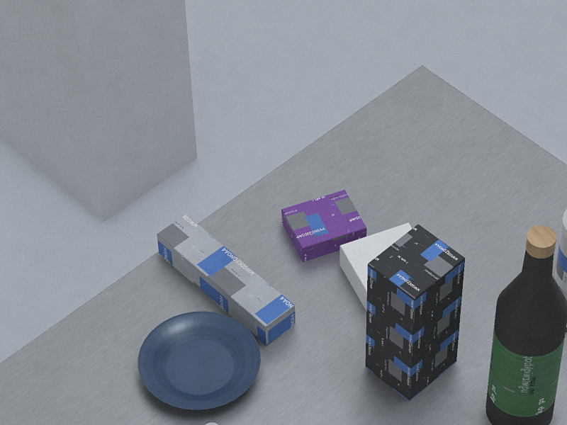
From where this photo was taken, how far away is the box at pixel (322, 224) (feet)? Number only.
7.5
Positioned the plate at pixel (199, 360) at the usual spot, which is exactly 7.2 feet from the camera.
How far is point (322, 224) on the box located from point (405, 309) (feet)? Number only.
0.9
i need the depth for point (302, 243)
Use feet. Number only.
7.5
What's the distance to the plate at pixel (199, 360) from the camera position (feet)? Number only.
7.2
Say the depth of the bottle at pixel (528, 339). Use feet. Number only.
6.5
